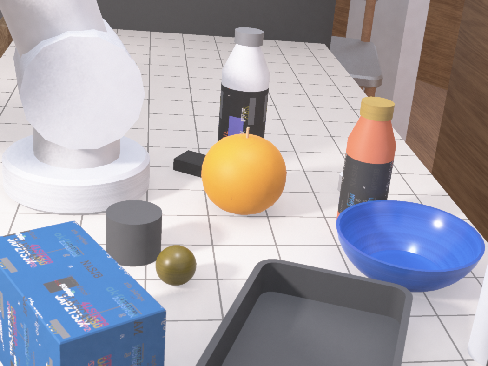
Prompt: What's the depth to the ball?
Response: 56cm.

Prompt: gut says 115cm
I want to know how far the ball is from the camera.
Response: 56cm.

